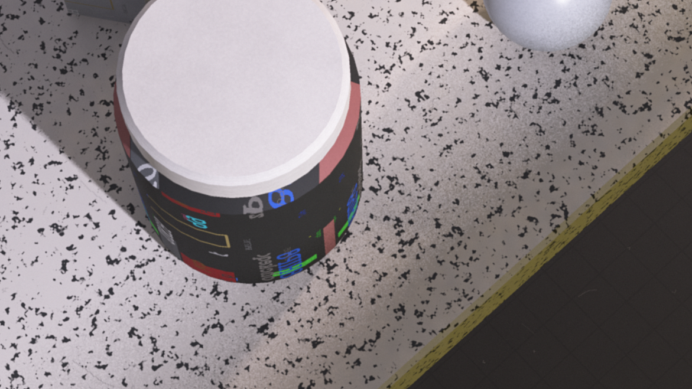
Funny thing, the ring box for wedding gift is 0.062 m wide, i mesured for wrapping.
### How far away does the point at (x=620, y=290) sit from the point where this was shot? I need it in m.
Around 1.373 m.

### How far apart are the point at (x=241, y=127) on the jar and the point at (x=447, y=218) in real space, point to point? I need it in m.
Around 0.119 m.

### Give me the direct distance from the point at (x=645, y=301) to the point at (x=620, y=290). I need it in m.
Around 0.017 m.

